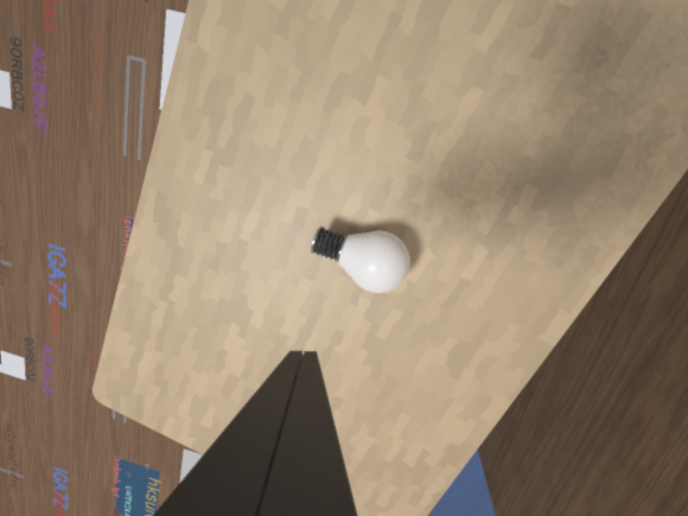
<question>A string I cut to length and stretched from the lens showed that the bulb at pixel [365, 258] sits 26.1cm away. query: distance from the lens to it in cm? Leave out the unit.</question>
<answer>26.1</answer>
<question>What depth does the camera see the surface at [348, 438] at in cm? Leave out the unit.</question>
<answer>36.7</answer>
